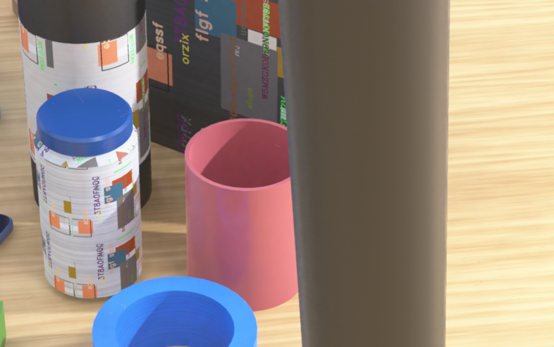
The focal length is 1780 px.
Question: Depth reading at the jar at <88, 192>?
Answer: 46 inches

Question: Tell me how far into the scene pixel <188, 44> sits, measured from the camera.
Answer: 51.4 inches

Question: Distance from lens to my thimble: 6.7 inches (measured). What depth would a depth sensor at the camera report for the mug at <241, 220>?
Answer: 46.2 inches

